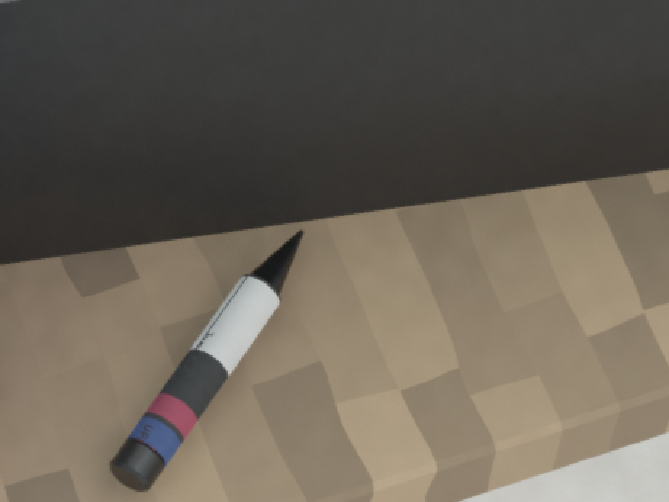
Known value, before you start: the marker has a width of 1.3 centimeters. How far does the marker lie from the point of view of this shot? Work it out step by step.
True size: about 1.3 cm (your figure)
Edge pixels: (193, 344), (231, 370)
Size in pixels = sqrt((231 - 193)^2 + (370 - 344)^2) = 46 px
Focal length: about 2370 px
Depth = focal length * true size / size in pixels = 2370 * 1.3 / 46 = 67.0 cm
